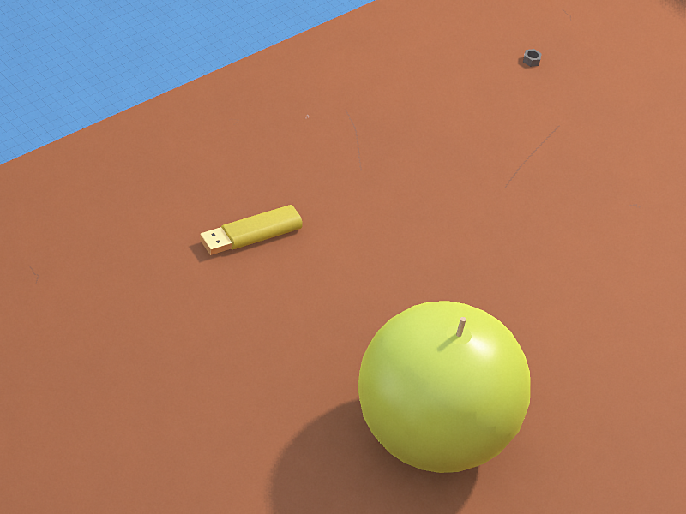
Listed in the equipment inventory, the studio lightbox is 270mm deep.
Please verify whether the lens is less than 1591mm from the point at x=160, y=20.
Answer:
no
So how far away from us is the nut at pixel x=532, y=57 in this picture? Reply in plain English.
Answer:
The nut at pixel x=532, y=57 has a depth from the camera of 952mm.
